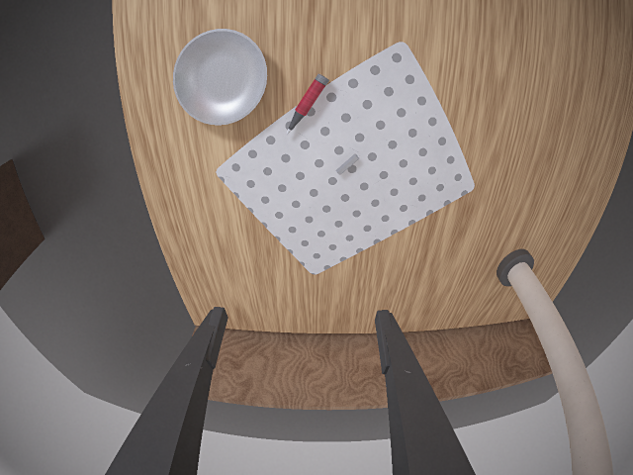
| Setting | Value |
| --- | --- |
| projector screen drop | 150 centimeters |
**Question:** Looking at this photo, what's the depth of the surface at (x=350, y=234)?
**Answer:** 45 centimeters.

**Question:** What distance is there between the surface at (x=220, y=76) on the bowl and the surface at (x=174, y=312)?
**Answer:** 162 centimeters.

